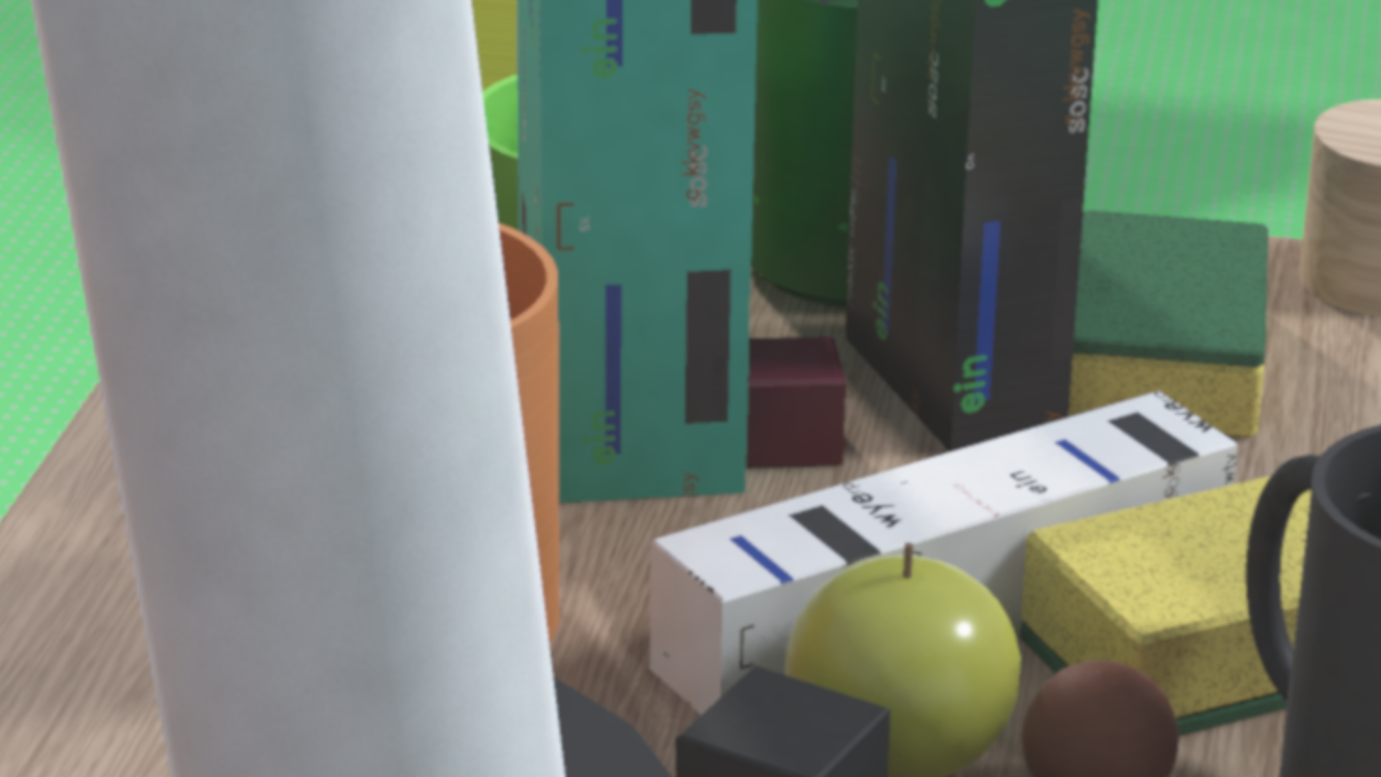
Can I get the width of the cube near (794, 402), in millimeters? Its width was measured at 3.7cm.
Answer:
37 mm
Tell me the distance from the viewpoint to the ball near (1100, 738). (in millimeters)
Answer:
about 1215 mm
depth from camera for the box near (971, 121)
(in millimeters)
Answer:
about 1386 mm
